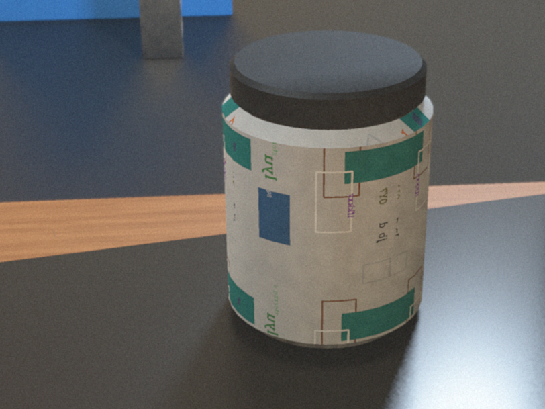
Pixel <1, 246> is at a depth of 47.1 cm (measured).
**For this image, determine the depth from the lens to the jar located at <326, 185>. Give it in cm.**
34.6

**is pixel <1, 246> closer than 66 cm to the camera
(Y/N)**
Y

